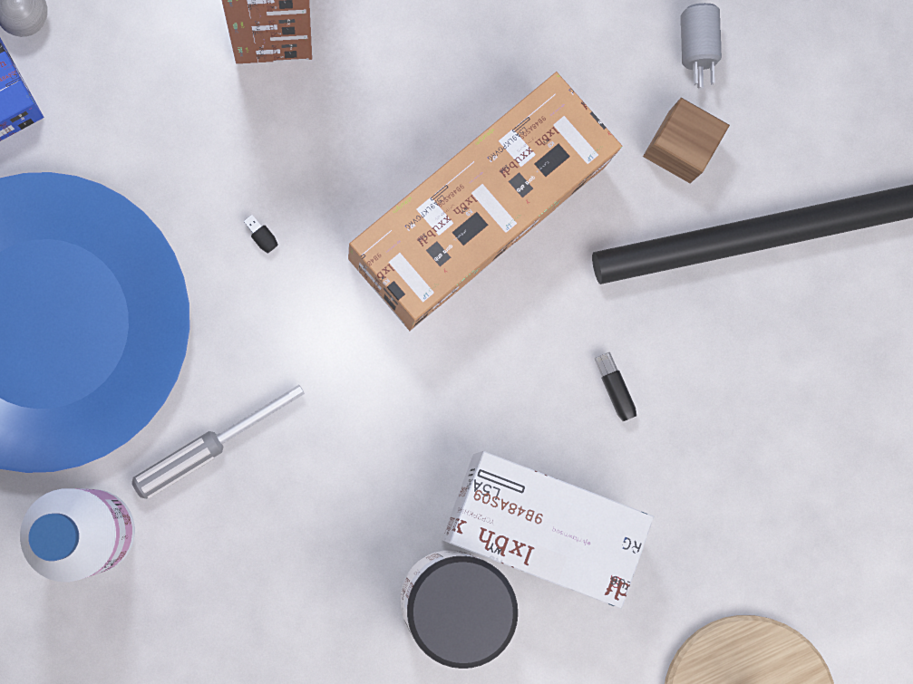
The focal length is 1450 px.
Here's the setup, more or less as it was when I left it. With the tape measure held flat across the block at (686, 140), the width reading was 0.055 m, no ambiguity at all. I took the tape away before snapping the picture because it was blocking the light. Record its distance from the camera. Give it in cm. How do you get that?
Actual size ≈ 5.5 cm (given)
Edges: (661, 126), (712, 155)
Apparent size = √((712 − 661)² + (155 − 126)²) = 59 px
Distance from the camera = focal length × actual size ÷ apparent size = 1450 × 5.5 ÷ 59 = 135.2 cm
